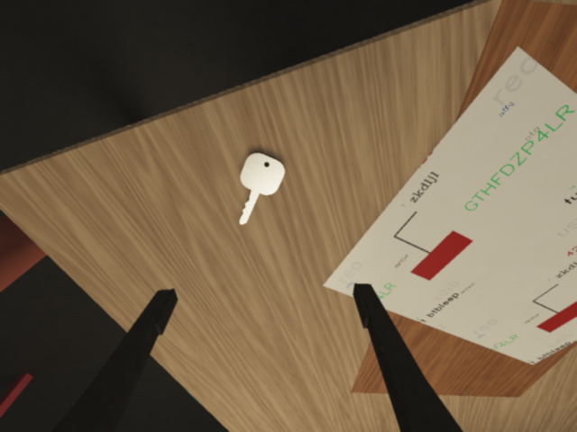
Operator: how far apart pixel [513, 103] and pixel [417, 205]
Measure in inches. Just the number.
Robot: 3.3
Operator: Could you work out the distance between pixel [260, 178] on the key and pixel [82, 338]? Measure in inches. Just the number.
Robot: 76.6
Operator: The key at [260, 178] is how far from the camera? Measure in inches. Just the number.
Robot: 7.1
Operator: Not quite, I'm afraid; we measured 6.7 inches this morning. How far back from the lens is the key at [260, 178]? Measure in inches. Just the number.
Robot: 6.7
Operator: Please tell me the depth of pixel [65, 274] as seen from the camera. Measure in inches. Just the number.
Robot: 46.3
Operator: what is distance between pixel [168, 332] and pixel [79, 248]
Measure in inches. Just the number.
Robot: 4.6
